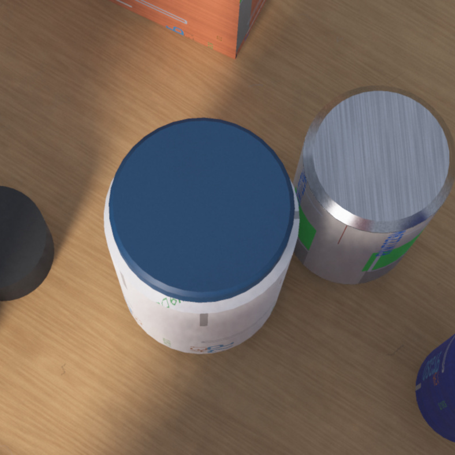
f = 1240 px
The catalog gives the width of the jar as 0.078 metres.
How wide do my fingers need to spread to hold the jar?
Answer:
Using the given value, 0.078 metres.
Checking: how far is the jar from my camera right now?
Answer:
0.483 metres from the camera.
